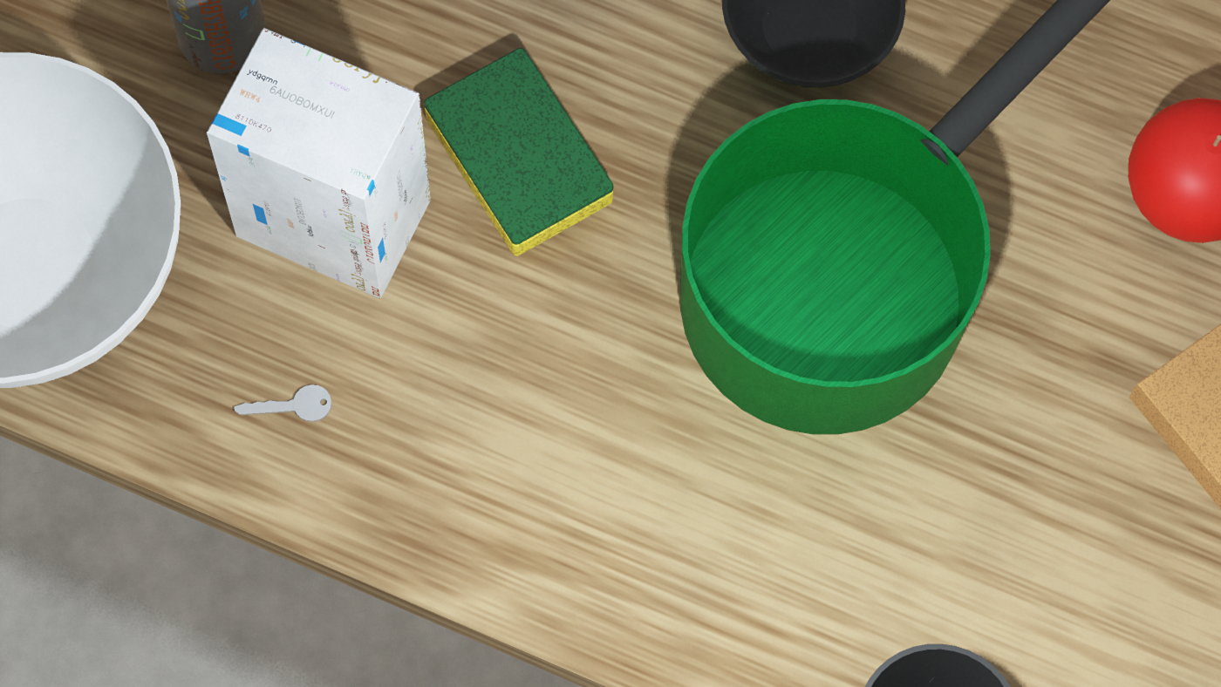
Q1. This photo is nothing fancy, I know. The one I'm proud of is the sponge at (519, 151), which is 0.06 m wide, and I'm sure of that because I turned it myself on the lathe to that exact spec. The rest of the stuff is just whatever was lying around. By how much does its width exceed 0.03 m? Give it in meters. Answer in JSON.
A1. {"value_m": 0.03}

